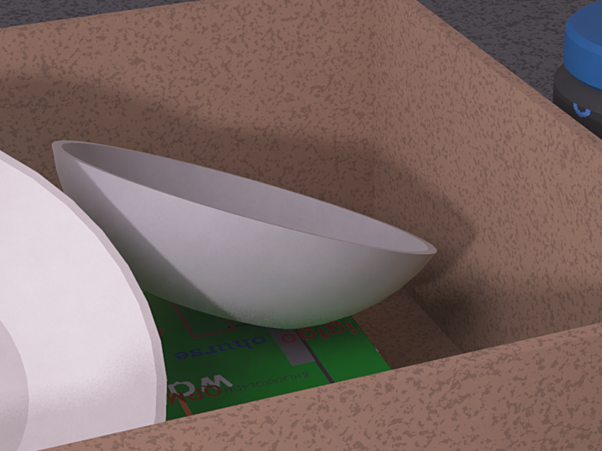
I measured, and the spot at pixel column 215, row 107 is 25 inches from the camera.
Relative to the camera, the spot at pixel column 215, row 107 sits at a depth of 25 inches.
